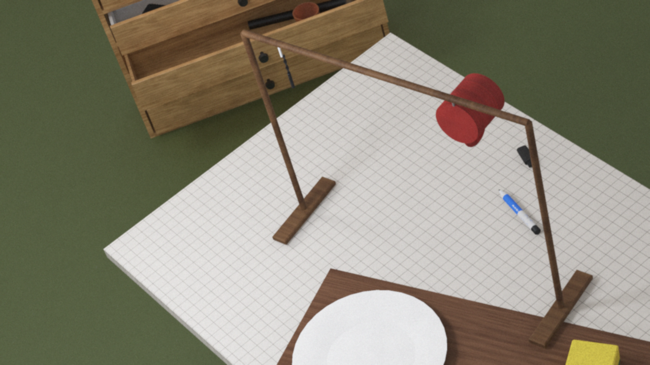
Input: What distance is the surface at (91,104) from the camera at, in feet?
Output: 15.1 ft.
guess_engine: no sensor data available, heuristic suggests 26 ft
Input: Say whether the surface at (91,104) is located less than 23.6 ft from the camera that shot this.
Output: Yes.
